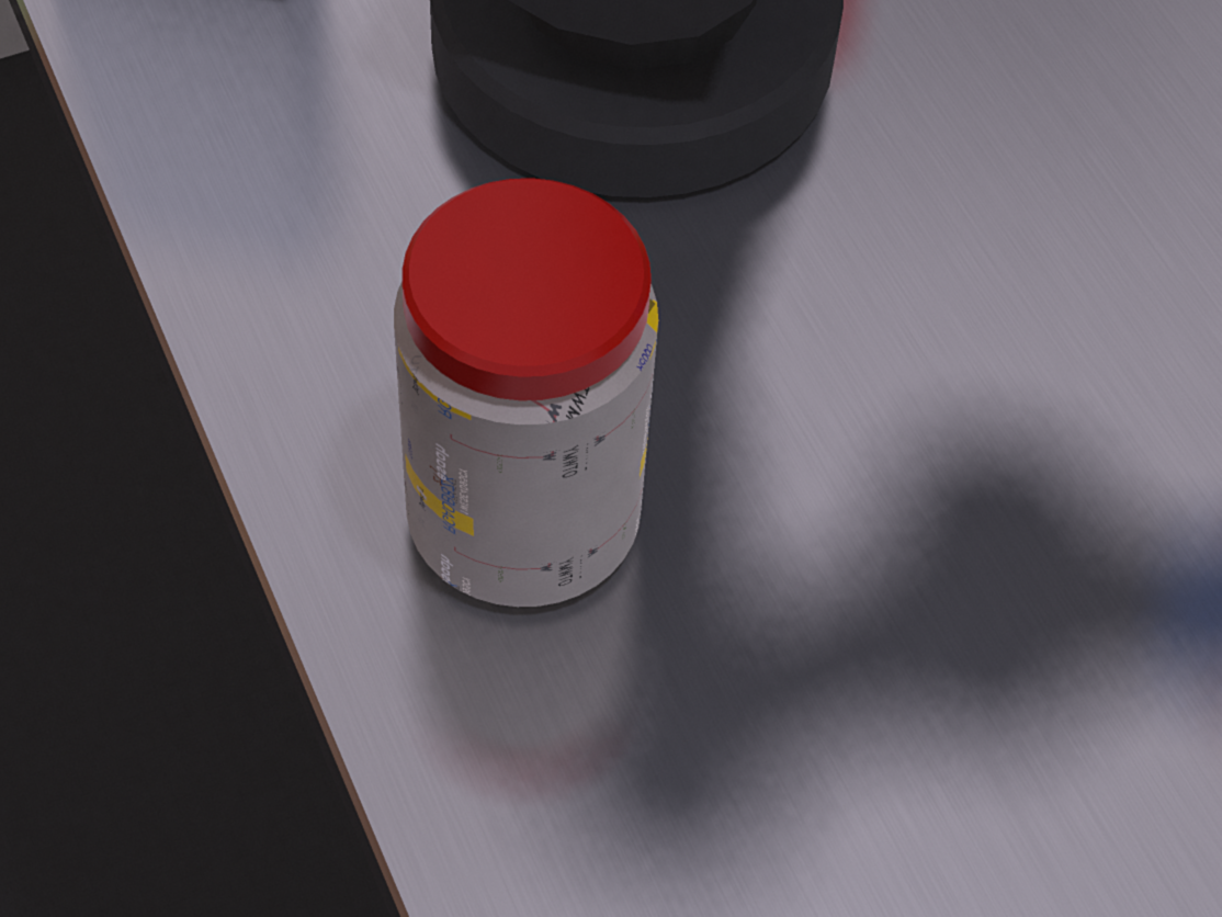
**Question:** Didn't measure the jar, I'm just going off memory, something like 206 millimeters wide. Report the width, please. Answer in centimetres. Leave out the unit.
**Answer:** 6.9

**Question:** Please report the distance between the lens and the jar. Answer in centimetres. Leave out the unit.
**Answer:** 61.1

